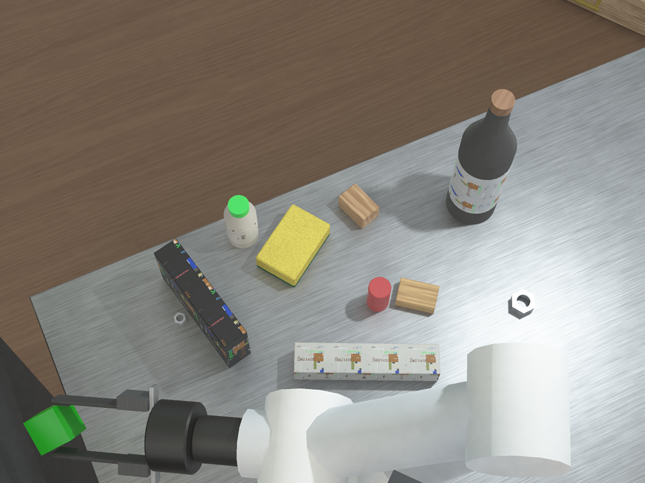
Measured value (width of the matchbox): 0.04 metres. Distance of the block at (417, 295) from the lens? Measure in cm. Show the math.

Real span ≈ 5.7 cm
Opposite edges: (397, 291), (436, 299)
Apparent span = √((436 - 397)² + (299 - 291)²) = 40 px
Focal length ≈ 1040 px
Distance from the camera = focal length × real span / apparent span = 1040 × 5.7 / 40 = 148.2 cm
